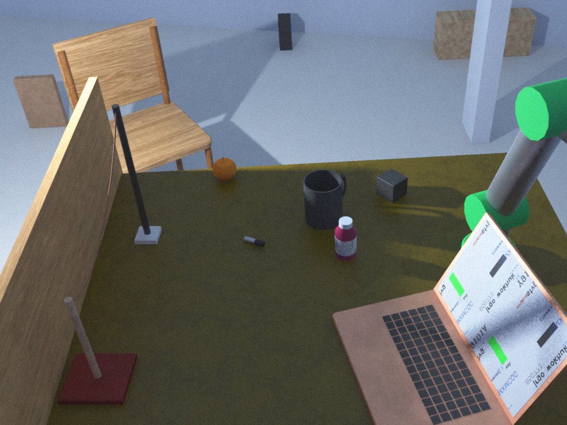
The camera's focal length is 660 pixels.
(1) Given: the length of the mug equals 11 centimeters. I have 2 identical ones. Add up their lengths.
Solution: 22 centimeters
